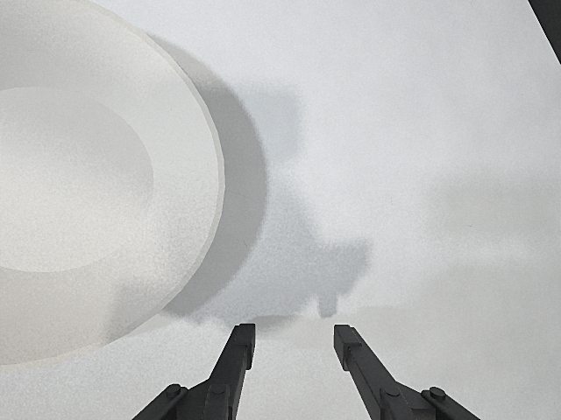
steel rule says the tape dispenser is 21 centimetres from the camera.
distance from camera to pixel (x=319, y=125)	17 centimetres
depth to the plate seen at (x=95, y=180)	12.5 centimetres
